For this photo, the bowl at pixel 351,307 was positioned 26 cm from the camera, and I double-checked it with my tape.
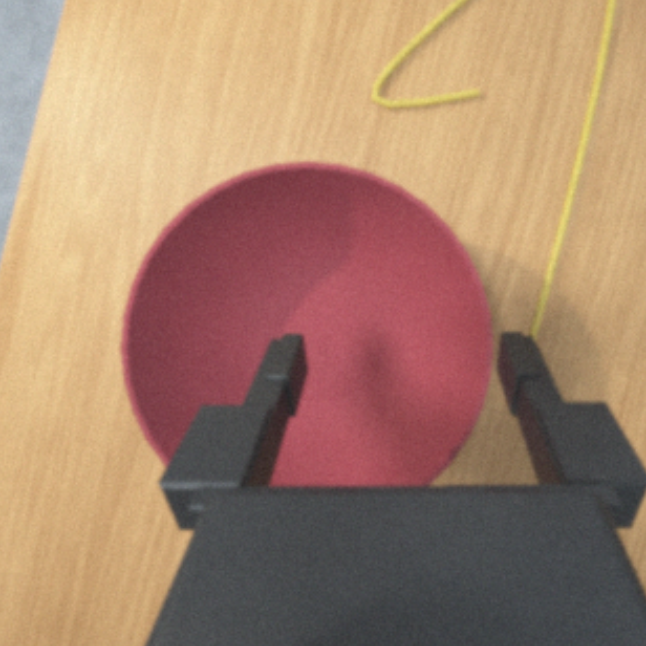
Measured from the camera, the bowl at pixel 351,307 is 26 cm away.
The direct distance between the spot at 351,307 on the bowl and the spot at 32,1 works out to 117 cm.
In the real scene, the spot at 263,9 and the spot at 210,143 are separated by 8.9 cm, point to point.
